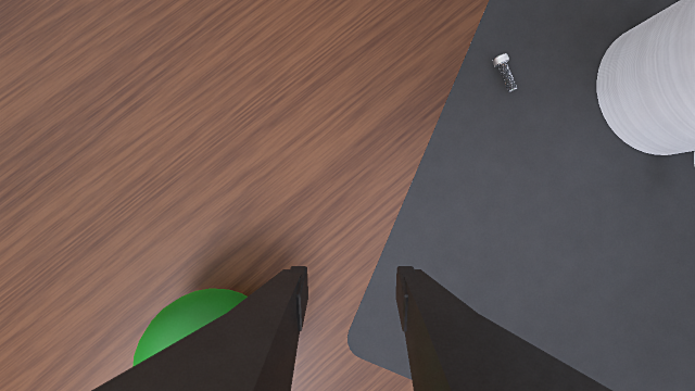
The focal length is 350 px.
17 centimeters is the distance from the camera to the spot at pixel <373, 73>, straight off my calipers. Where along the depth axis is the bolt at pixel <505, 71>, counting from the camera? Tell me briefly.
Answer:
The depth is 16.9 centimeters.
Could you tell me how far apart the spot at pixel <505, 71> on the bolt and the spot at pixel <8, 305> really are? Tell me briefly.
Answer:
Straight line: 24.8 centimeters.
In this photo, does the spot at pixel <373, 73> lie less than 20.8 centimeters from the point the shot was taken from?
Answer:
Yes.
